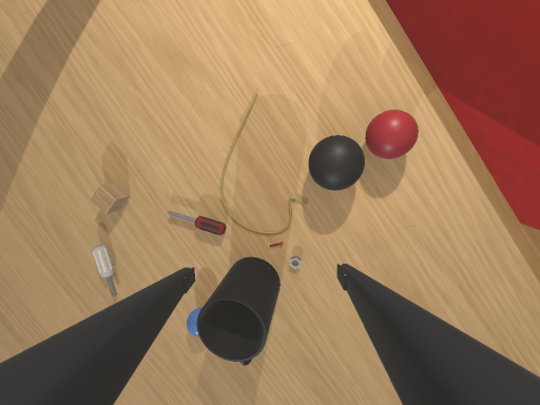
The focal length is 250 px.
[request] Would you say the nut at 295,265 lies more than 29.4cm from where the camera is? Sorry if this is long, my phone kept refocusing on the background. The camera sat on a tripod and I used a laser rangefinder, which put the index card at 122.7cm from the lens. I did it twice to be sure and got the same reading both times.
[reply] yes
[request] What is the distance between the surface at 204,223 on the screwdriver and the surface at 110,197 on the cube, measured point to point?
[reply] 14.8cm
